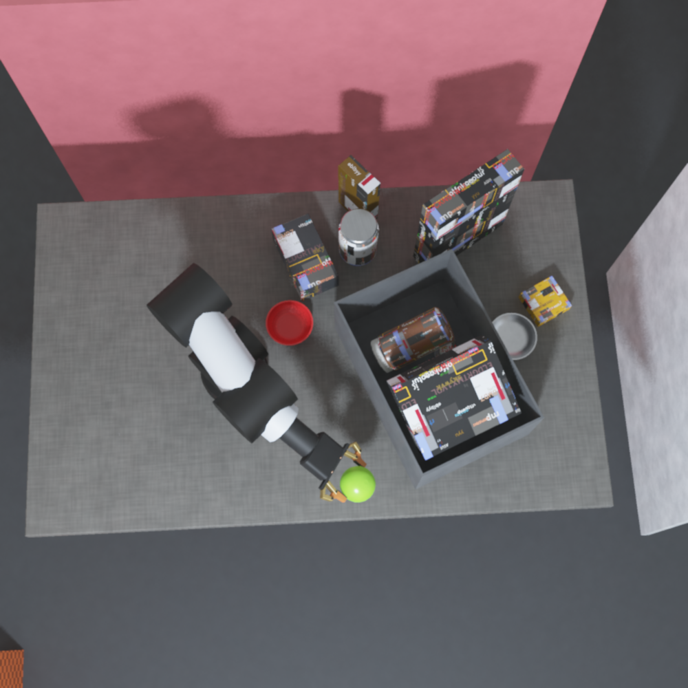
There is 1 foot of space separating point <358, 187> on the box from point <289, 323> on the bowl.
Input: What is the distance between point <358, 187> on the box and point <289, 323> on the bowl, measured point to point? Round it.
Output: Straight line: 1 foot.
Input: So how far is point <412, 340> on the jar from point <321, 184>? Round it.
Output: 3 feet
